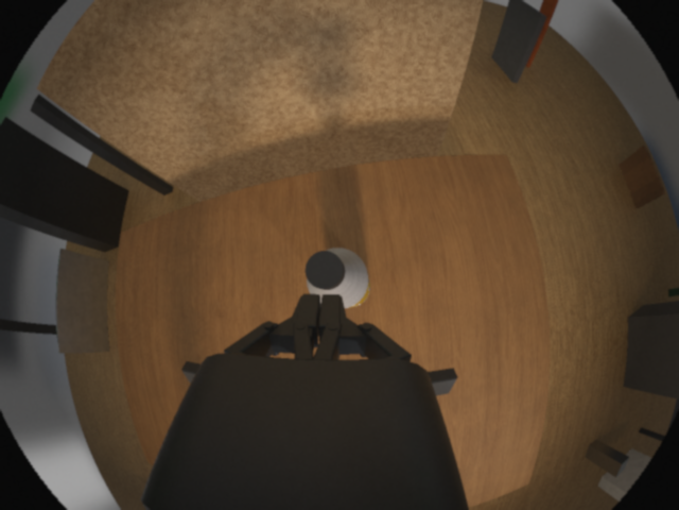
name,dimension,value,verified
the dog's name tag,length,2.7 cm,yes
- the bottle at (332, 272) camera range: 17.6 cm.
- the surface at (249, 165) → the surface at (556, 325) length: 171.1 cm.
